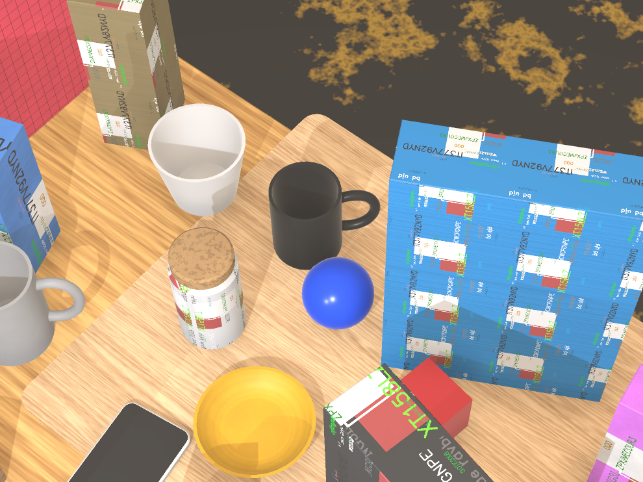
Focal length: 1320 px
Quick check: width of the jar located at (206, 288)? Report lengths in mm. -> Around 59 mm
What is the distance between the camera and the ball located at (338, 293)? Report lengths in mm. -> Around 1181 mm
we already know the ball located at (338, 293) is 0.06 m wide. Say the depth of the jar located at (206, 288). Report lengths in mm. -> Around 1043 mm
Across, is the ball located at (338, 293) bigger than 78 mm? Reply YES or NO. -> NO
